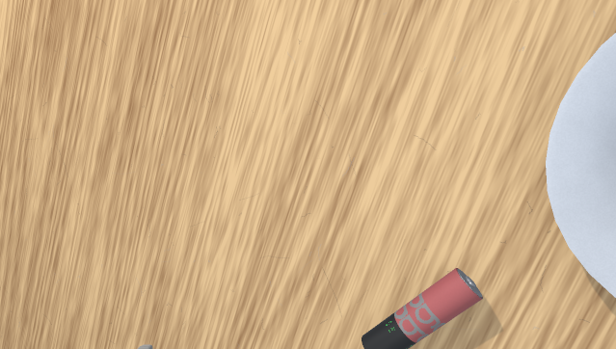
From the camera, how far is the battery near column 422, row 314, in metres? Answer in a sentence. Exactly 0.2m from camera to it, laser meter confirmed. The distance between the lens and the battery near column 422, row 314 is 0.2m.
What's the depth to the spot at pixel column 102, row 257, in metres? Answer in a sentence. The camera sees the spot at pixel column 102, row 257 at a depth of 0.295m.
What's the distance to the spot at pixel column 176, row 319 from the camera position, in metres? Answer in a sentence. The distance between the lens and the spot at pixel column 176, row 319 is 0.274m.
